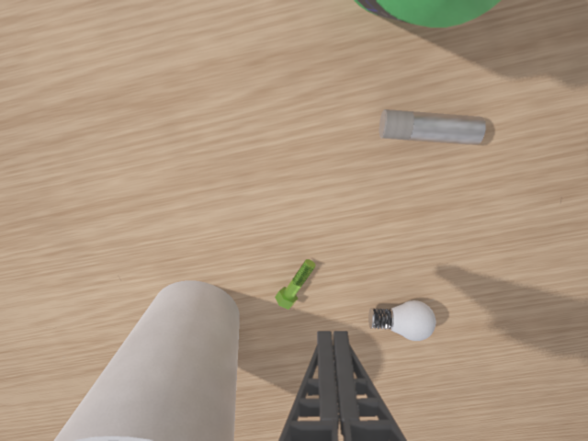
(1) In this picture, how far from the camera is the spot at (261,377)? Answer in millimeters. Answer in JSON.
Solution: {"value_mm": 303}
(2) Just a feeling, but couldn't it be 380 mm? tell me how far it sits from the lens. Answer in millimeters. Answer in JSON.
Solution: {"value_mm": 303}
